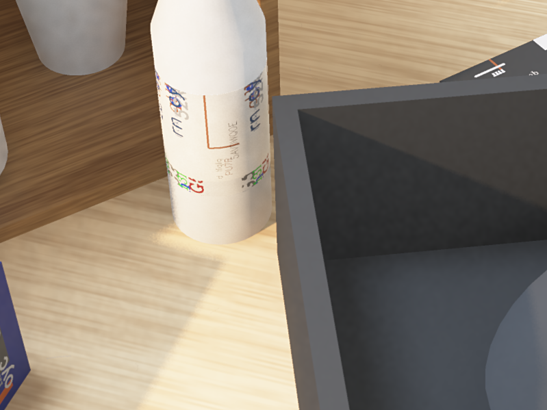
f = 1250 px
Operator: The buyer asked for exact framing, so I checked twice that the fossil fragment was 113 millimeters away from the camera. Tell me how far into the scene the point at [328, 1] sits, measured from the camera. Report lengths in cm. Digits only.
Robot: 89.3
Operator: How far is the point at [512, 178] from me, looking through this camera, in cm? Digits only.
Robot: 68.3
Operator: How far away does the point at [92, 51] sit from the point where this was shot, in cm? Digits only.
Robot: 80.9
